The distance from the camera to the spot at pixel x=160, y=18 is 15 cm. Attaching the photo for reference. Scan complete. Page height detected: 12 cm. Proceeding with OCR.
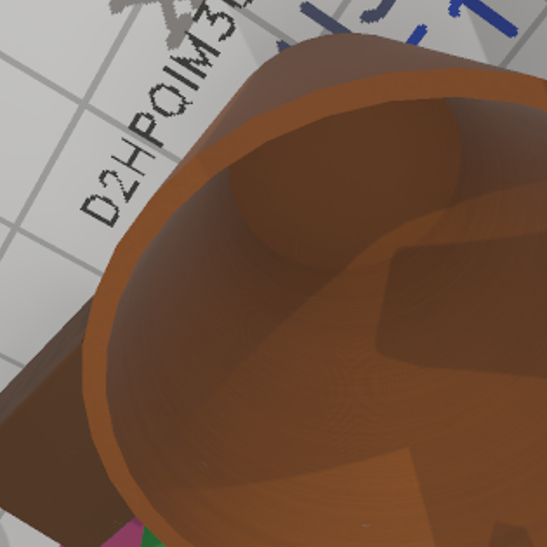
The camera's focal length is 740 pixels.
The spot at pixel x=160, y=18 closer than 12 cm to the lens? No.
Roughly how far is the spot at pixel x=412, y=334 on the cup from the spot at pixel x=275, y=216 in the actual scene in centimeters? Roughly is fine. 4 cm
